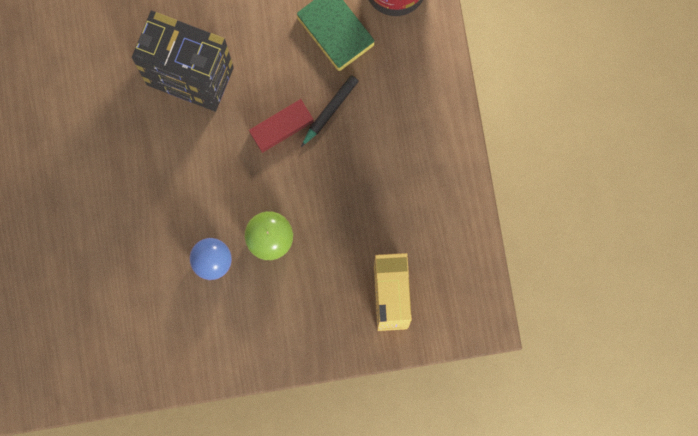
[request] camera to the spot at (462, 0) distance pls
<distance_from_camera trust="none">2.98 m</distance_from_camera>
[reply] 3.39 m
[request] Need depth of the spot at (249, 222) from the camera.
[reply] 2.54 m
